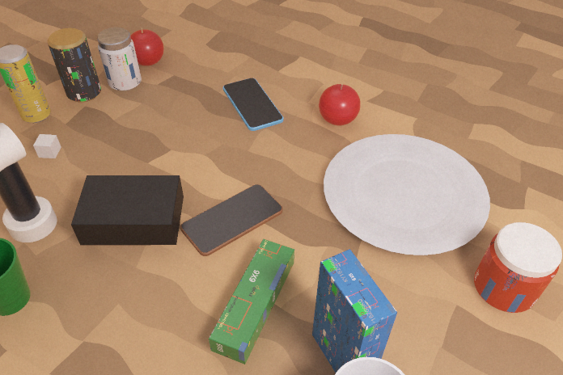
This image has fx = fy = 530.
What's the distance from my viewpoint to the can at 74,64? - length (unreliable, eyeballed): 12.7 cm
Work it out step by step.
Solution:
Real span ≈ 13.2 cm
Edges: (63, 29), (87, 101)
Span in pixels = √((87 - 63)² + (101 - 29)²) = 76 px
Distance = focal length × real span / span in pixels = 530 × 13.2 / 76 = 92.1 cm
